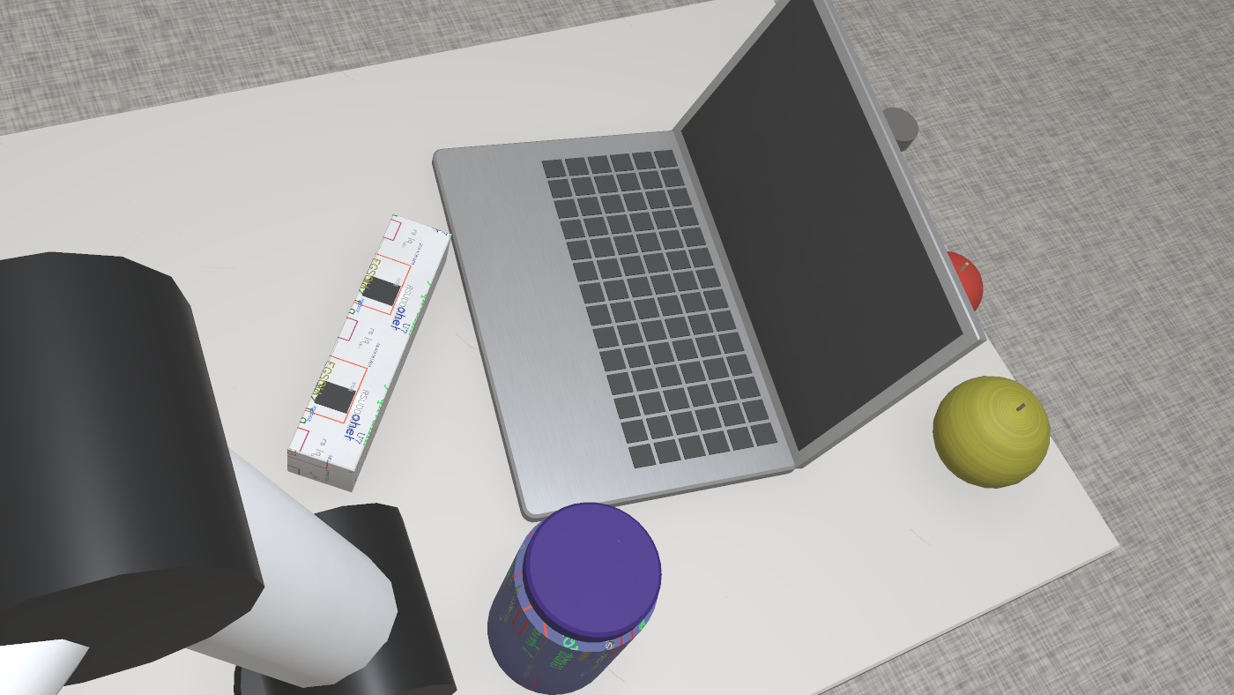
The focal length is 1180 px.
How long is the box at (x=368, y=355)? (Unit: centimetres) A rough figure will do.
20
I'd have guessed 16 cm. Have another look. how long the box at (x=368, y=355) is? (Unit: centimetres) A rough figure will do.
20
